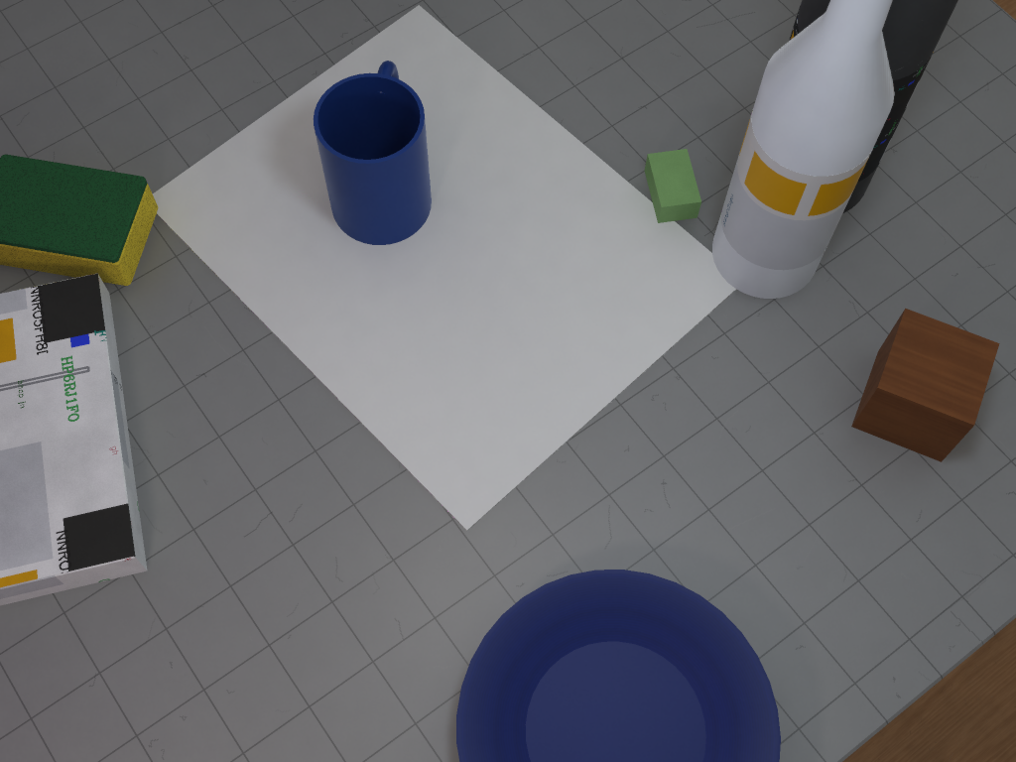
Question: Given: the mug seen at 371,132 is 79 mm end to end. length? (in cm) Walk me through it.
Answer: Physical size = 7.9 cm (given)
No estimate is needed, so the answer is 7.9 cm.
